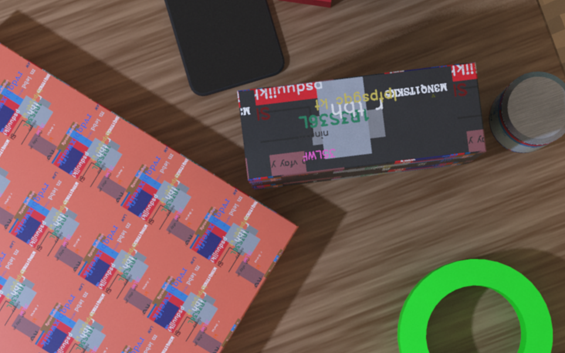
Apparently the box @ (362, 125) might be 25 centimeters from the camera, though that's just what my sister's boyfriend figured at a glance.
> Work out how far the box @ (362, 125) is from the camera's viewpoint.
Roughly 176 centimeters.
